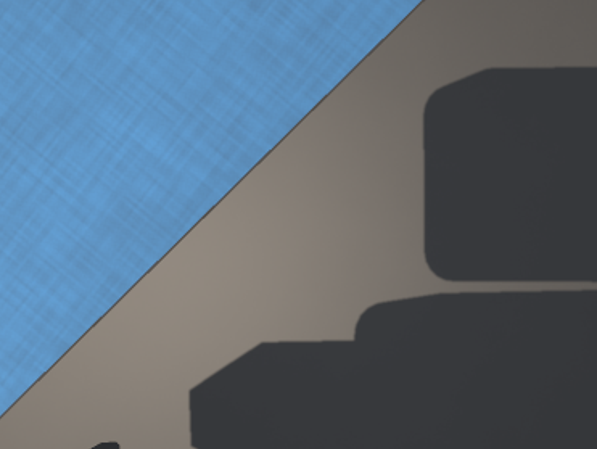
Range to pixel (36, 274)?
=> The depth is 214 mm.
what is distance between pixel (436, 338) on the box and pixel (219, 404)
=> About 61 mm.
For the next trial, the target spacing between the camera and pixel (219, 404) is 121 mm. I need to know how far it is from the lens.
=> I'd estimate 129 mm.
